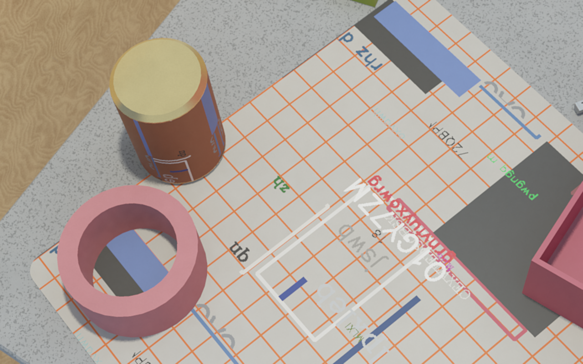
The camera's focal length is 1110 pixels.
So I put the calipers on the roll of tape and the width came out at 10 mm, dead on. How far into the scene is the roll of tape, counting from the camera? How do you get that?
10 mm can't be right, so I'll go by the picture.
Actual size ≈ 10.5 cm
Edges: (72, 297), (194, 225)
Apparent size = √((194 - 72)² + (297 - 225)²) = 142 px
Depth = focal length × actual size / apparent size = 1110 × 10.5 / 142 = 82.1 cm
